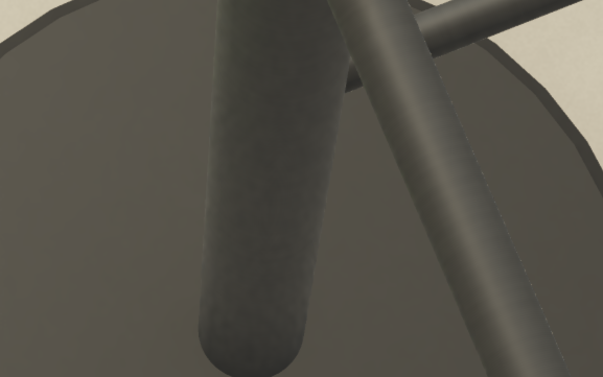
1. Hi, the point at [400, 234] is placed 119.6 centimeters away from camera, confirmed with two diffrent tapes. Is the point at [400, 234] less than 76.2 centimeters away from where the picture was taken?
No
